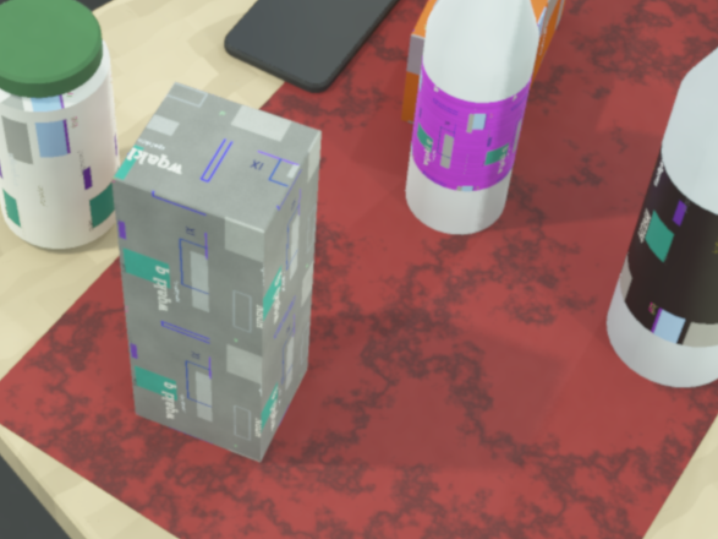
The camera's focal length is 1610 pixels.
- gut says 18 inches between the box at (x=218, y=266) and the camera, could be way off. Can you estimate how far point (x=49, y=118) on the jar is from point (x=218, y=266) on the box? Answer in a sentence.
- The 3D distance between point (x=218, y=266) on the box and point (x=49, y=118) on the jar comes to 6.4 inches.
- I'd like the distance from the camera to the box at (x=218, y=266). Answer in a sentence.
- The range from the camera to the box at (x=218, y=266) is 28.5 inches.
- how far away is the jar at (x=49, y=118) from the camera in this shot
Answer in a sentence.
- Measured from the camera, the jar at (x=49, y=118) is 32.7 inches away.
